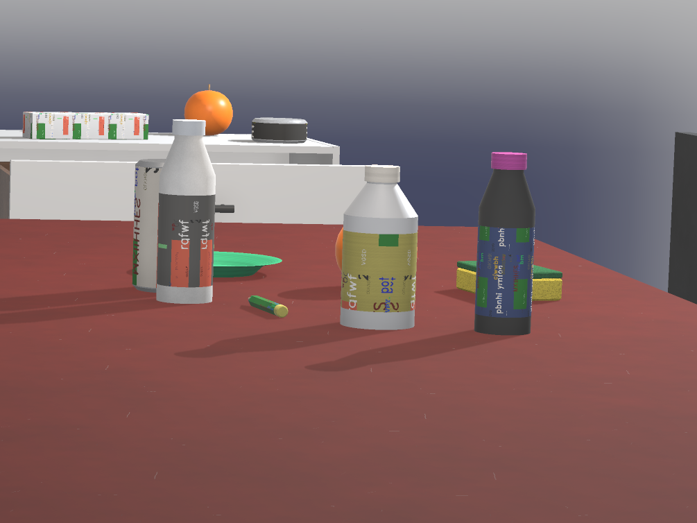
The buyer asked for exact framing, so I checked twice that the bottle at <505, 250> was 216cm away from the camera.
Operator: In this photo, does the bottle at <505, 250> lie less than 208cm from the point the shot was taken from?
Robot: No.
